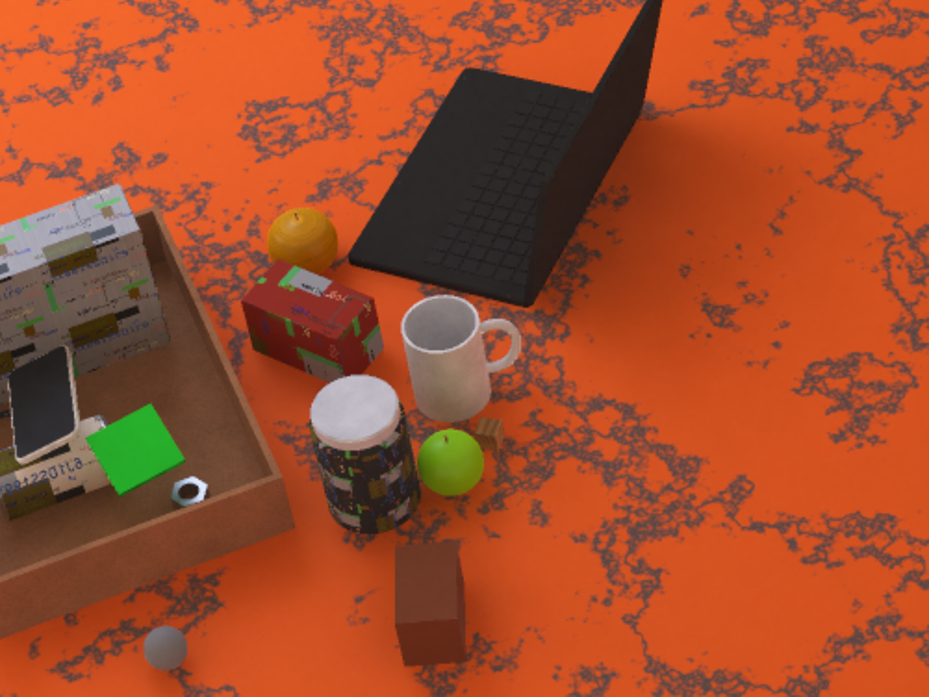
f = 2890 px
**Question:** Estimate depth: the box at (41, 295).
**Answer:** around 278cm

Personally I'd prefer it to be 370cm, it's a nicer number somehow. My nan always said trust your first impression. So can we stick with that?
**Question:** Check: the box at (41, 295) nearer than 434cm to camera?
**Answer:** yes

